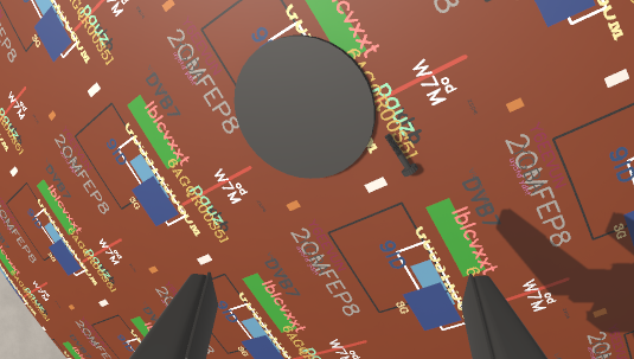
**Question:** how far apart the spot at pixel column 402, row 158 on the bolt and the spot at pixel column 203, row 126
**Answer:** ~132 mm

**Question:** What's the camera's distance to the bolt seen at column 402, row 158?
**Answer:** ~280 mm

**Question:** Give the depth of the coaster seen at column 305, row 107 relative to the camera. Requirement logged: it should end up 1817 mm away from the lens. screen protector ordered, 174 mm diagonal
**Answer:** ~289 mm

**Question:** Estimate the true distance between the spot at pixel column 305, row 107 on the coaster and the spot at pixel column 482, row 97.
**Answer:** ~101 mm

